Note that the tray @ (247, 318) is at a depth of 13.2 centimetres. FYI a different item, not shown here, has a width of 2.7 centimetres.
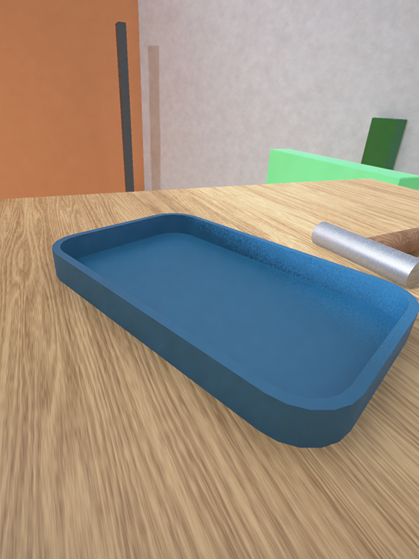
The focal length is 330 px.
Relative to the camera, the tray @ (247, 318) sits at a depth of 13.2 centimetres.
